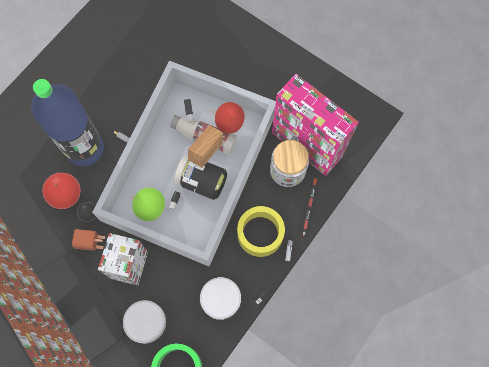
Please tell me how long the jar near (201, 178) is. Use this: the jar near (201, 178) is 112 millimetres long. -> 112 millimetres
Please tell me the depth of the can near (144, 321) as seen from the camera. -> 1309 millimetres
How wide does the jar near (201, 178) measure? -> 70 millimetres
